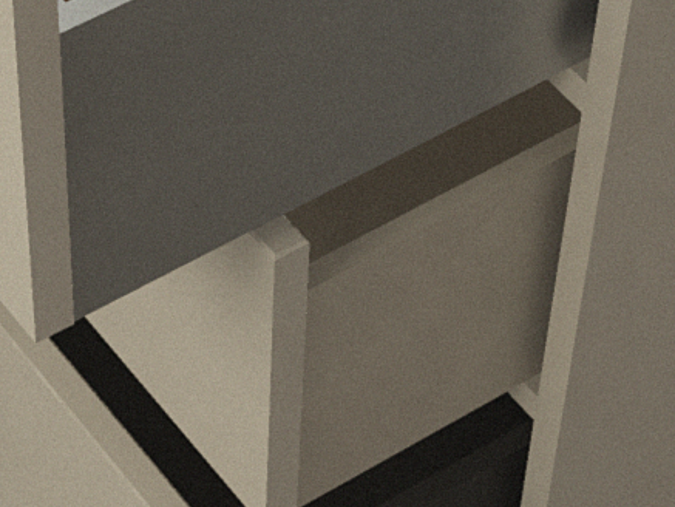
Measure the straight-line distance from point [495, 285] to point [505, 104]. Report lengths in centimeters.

14.6 cm.

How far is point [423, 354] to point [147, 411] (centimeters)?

24.2 cm.

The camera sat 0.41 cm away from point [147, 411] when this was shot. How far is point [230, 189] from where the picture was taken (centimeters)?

76.2 cm.

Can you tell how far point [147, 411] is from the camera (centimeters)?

About 110.2 cm, going by the photo. Is 0.41 cm a typo?

